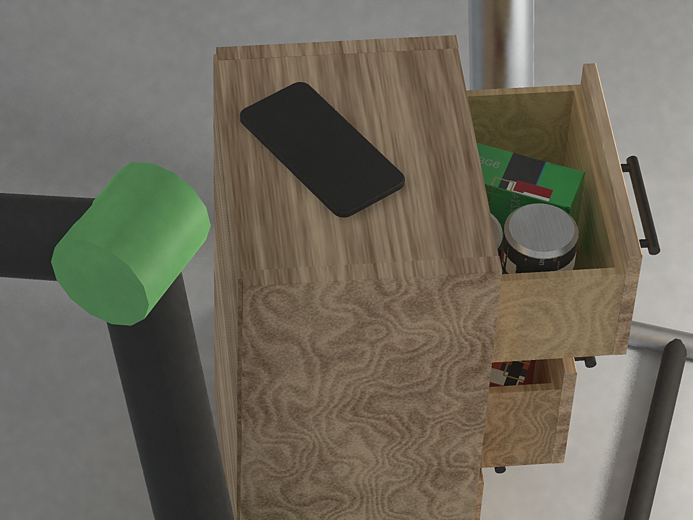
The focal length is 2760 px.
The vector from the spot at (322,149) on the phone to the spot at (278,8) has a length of 0.87m.
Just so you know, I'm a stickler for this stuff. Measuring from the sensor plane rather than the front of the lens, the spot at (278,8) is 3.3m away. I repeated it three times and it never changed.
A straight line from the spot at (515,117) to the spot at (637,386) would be 0.44m long.
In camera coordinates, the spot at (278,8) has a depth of 3.3m.
